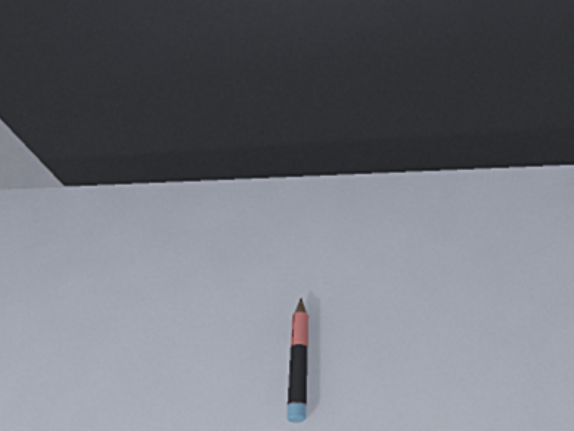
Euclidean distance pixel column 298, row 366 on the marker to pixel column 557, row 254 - 23 centimeters
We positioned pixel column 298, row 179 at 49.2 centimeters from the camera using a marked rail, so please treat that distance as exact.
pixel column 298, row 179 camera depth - 49.2 centimeters
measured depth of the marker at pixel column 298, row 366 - 31.8 centimeters
